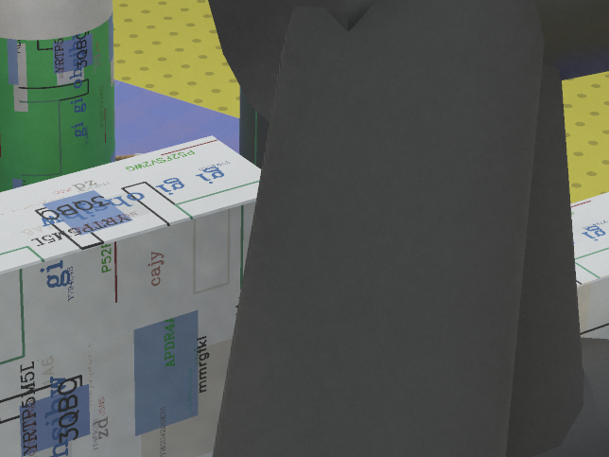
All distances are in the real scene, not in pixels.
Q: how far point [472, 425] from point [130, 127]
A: approx. 931 mm
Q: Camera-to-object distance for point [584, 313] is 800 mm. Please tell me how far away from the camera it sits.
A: 800 mm
